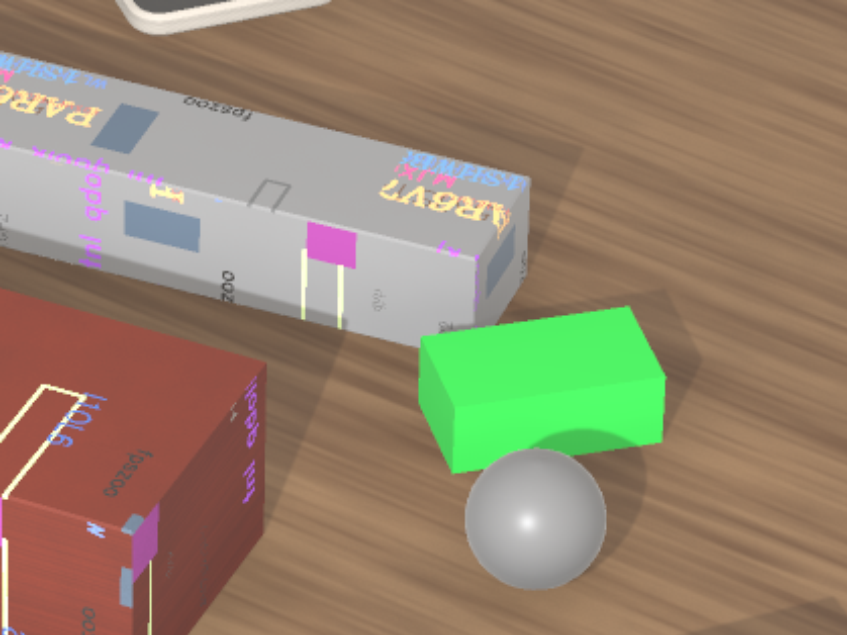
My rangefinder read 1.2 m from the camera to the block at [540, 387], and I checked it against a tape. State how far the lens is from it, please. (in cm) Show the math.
Depth = 120.0 cm (your figure)
Answer: 120.0 cm
